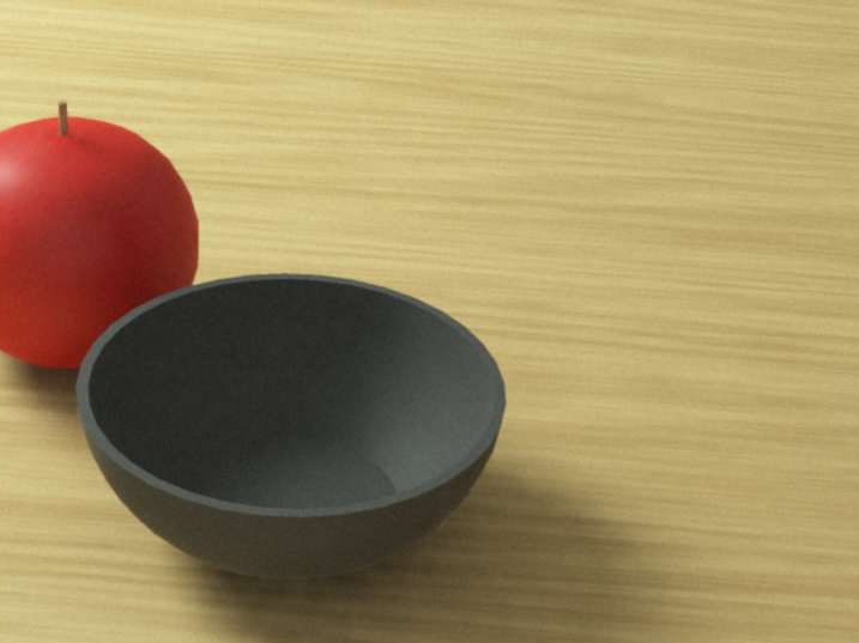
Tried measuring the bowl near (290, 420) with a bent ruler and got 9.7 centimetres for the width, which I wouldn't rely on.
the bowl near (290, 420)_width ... 10.3 centimetres
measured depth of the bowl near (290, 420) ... 52.3 centimetres
